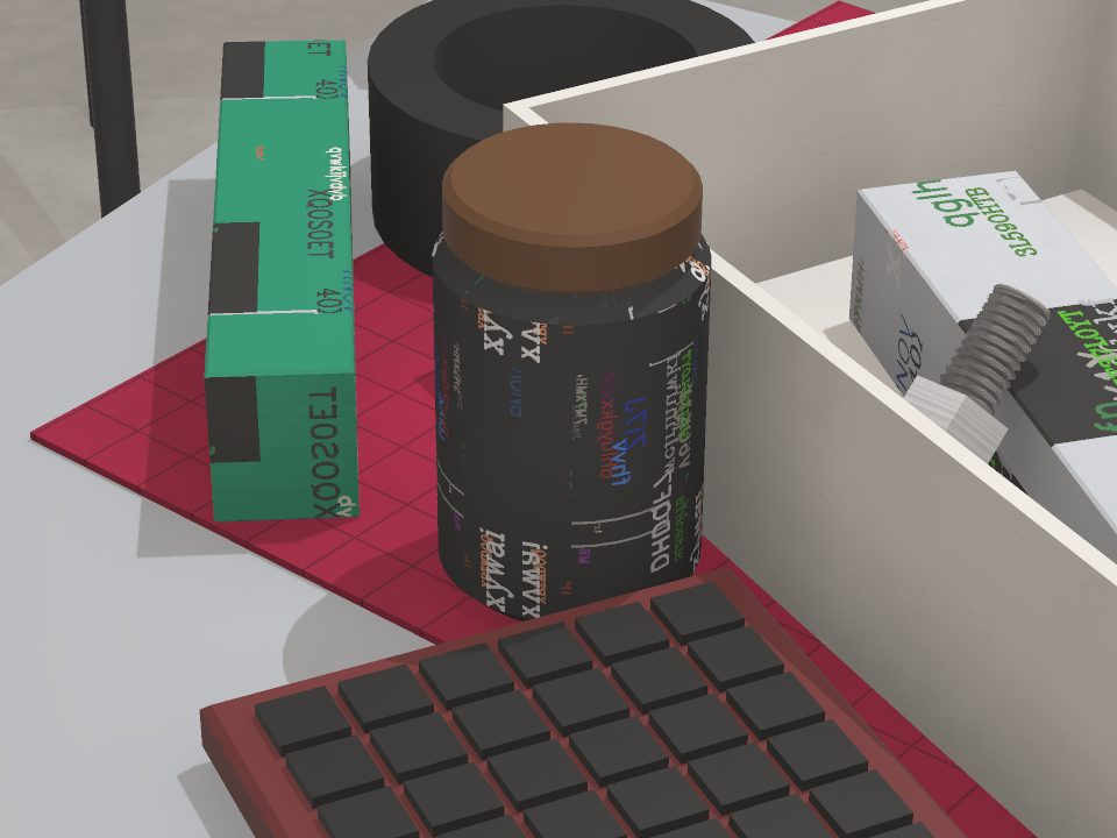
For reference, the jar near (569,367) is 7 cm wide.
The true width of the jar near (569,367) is 7 cm.
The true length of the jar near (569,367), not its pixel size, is 13 cm.
